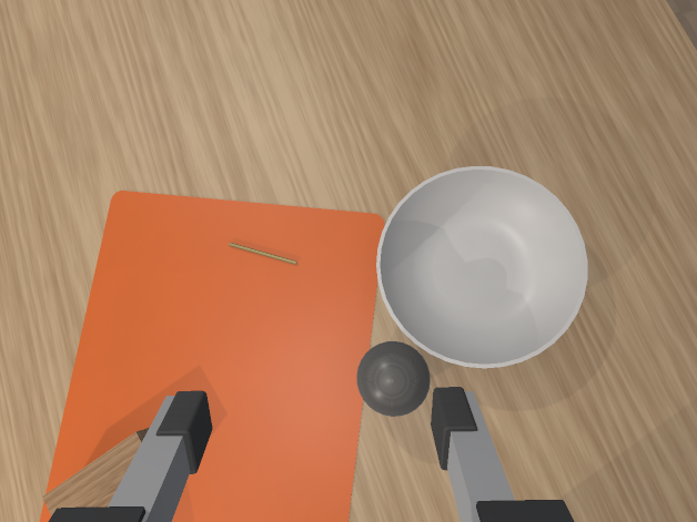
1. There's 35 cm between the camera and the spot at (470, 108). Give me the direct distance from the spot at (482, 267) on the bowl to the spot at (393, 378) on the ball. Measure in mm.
105 mm
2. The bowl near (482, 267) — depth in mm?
324 mm
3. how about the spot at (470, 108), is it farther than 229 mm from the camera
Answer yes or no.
yes
